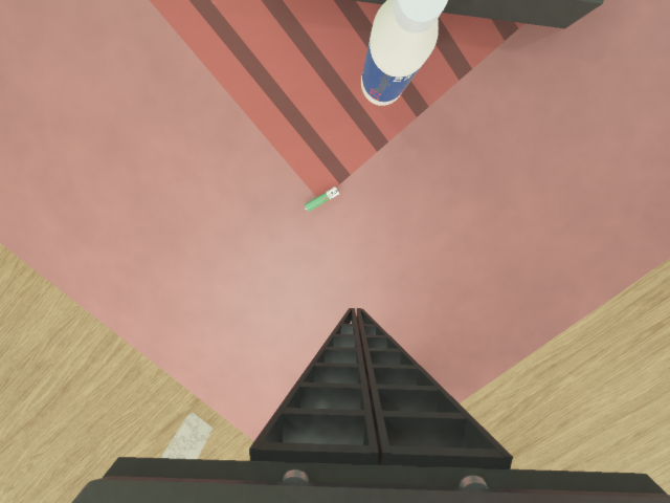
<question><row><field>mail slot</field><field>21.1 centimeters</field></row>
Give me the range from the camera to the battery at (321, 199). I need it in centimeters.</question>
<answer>About 32.6cm.</answer>
